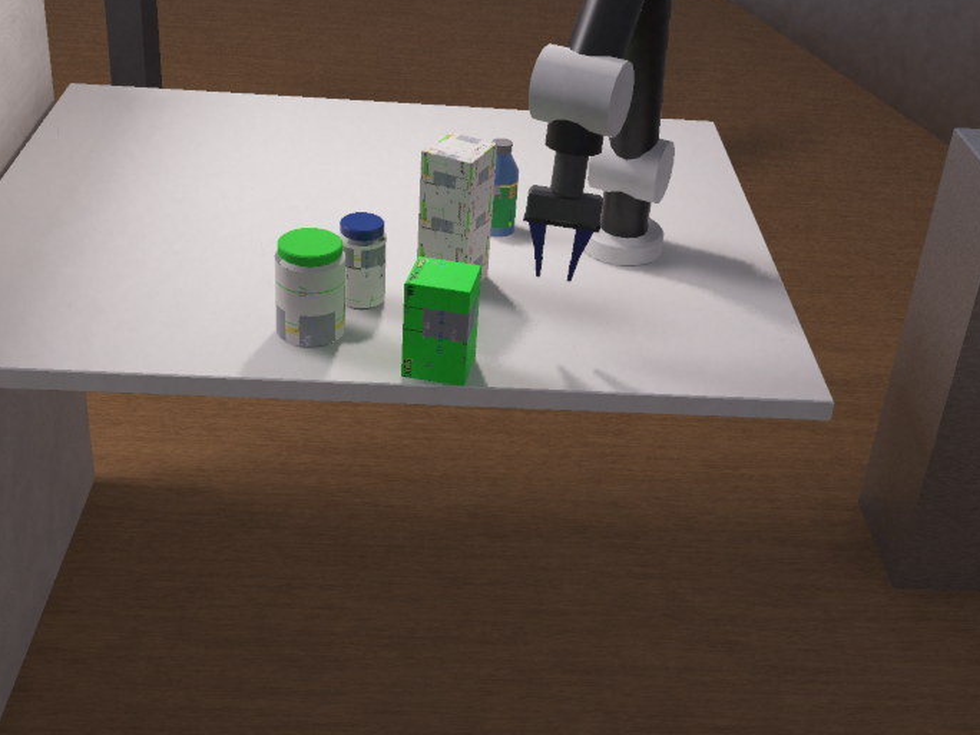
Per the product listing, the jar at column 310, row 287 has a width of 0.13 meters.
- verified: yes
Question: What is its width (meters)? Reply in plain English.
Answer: 0.13 meters wide.

